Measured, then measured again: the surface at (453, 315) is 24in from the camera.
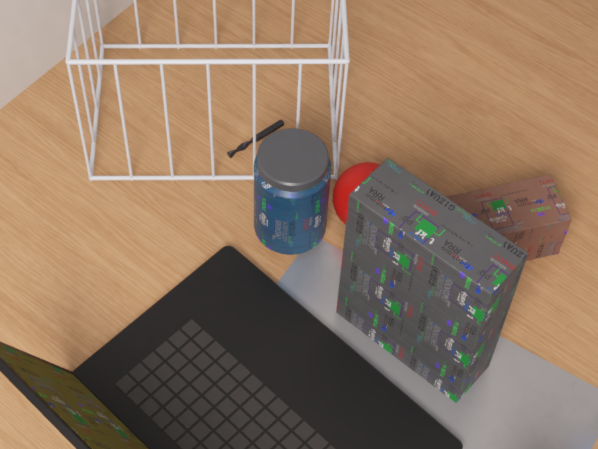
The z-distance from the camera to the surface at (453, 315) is 24in.
